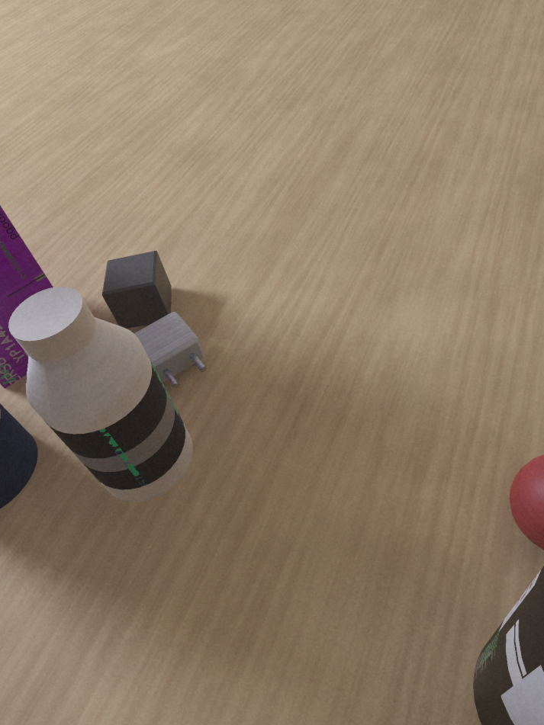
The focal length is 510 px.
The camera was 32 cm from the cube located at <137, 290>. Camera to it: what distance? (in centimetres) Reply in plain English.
The camera sees the cube located at <137, 290> at a depth of 32 cm.

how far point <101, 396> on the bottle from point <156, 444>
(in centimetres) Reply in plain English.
The segment joining point <101, 396> on the bottle and point <156, 444> has a length of 4.5 cm.

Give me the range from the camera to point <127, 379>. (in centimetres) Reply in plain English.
The distance between the lens and point <127, 379> is 20.8 cm.

